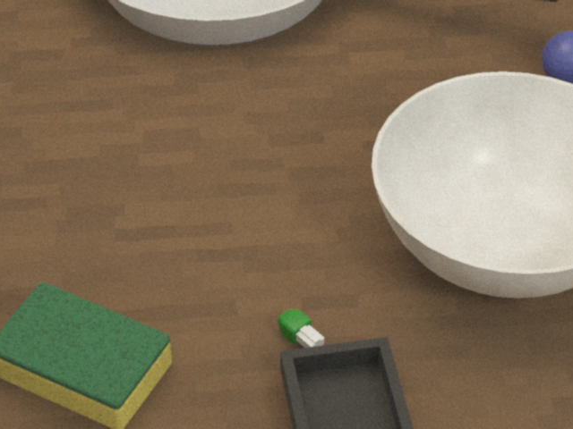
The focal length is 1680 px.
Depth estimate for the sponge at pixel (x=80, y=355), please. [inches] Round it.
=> 43 inches.
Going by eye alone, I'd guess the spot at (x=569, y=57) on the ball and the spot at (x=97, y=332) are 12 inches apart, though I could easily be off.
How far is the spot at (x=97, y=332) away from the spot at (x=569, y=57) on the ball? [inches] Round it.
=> 17 inches.
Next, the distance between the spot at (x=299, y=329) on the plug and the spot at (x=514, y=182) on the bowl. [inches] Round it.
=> 8 inches.
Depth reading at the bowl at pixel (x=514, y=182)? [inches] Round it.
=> 48 inches.
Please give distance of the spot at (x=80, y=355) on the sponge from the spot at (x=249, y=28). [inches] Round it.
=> 14 inches.
